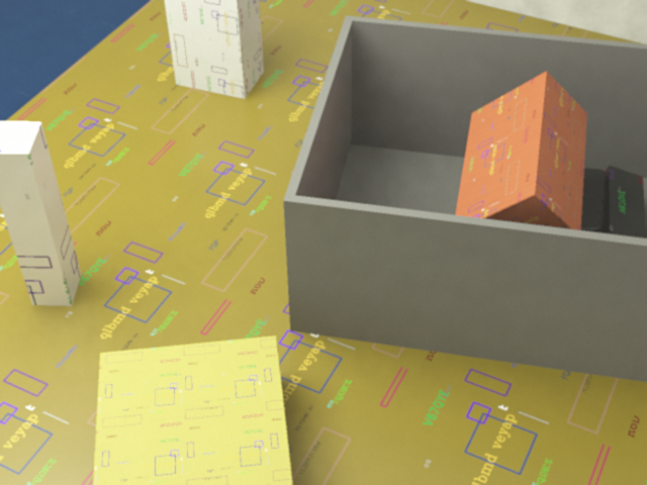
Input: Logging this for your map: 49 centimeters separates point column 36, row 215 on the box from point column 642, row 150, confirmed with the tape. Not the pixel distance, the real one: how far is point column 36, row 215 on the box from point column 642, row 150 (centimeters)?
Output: 49 centimeters
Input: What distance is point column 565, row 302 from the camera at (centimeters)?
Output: approximately 65.2 centimeters
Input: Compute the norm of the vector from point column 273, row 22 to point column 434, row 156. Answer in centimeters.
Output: approximately 27 centimeters
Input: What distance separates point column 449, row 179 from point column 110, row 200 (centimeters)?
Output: approximately 28.9 centimeters
